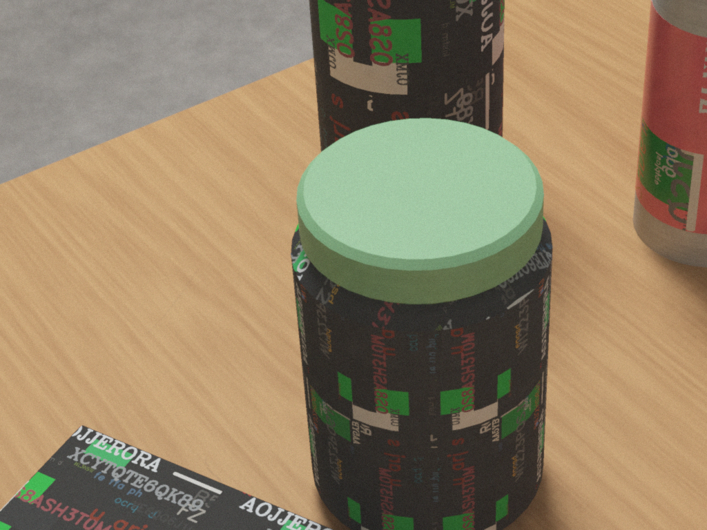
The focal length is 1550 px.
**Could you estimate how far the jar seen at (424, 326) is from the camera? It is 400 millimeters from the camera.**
400 millimeters

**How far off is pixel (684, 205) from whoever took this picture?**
approximately 543 millimeters

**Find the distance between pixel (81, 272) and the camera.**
approximately 572 millimeters

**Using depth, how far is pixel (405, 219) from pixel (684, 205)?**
approximately 173 millimeters

